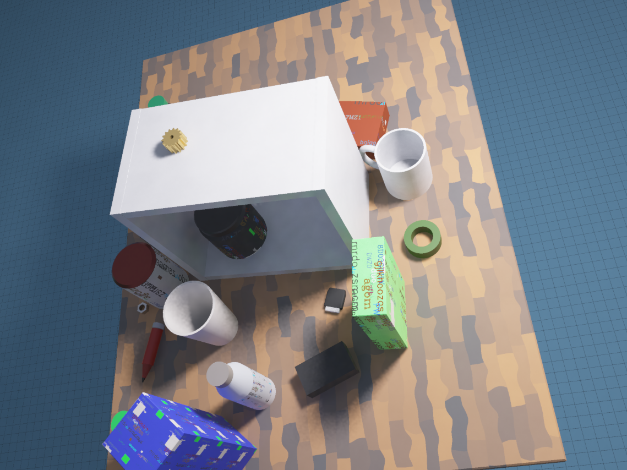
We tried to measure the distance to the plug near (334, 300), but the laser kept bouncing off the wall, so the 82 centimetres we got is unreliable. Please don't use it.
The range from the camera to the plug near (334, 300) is 82.5 centimetres.
